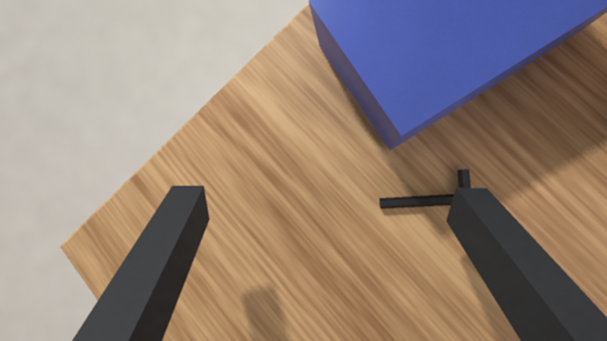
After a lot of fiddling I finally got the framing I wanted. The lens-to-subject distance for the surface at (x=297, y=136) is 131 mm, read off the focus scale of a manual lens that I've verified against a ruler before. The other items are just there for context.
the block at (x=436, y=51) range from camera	93 mm.
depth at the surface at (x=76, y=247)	144 mm.
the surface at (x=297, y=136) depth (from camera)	131 mm.
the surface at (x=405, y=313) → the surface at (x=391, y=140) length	65 mm.
